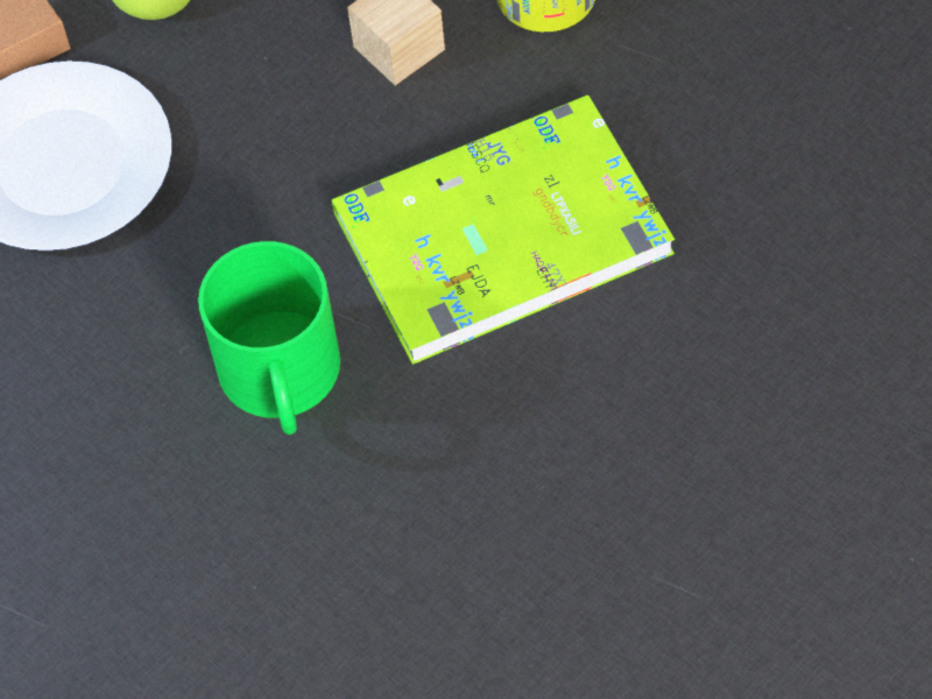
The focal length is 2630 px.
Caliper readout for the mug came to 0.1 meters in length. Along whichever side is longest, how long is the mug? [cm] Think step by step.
Actual size = 10.0 cm, as given
Answer: 10.0 cm
